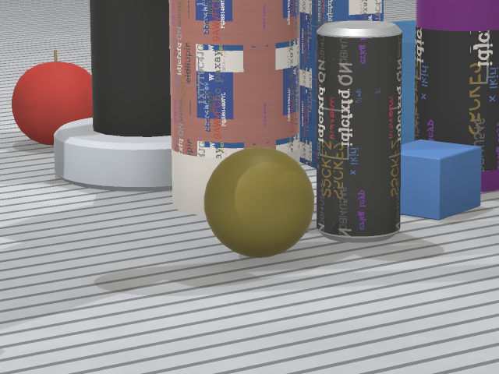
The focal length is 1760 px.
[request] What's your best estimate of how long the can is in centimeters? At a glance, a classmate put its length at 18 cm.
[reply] The longest visible dimension of the can is 13.9 cm.
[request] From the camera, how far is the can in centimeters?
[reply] The camera is separated from the can by 107.7 cm.
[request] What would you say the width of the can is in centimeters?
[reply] The can has a width of 5.2 cm.
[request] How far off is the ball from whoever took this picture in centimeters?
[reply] Relative to the camera, the ball sits at a depth of 102.4 cm.
